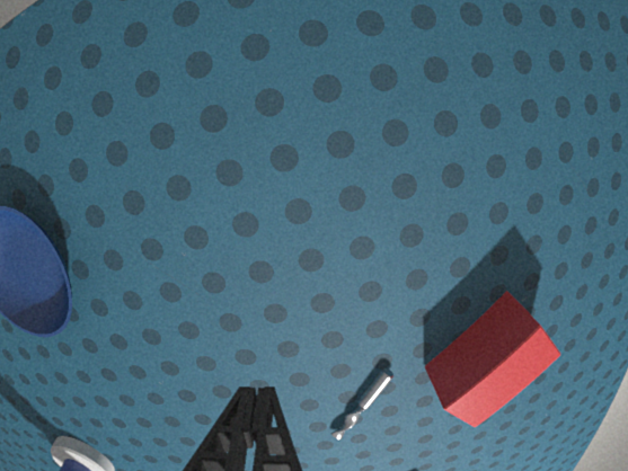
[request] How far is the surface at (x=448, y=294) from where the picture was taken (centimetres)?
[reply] 24.2 centimetres.
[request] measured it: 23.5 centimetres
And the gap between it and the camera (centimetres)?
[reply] 23.5 centimetres.
